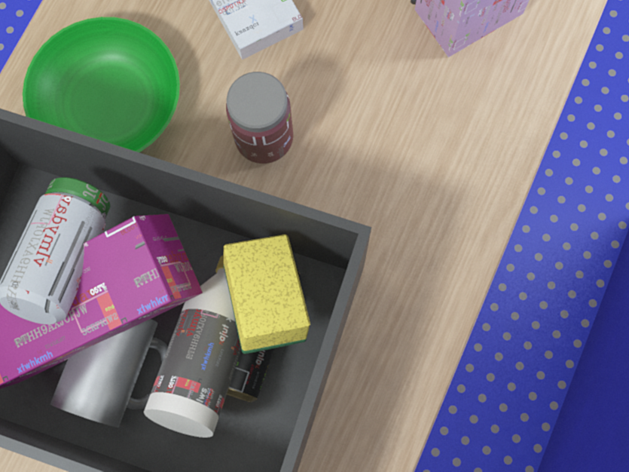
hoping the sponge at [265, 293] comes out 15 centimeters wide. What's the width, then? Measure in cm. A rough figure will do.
6 centimeters
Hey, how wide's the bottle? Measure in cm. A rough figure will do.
6 centimeters
